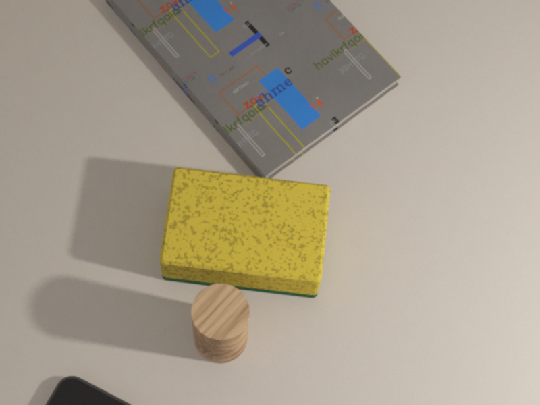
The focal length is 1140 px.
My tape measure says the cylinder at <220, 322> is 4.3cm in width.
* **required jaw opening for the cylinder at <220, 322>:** 4.3cm
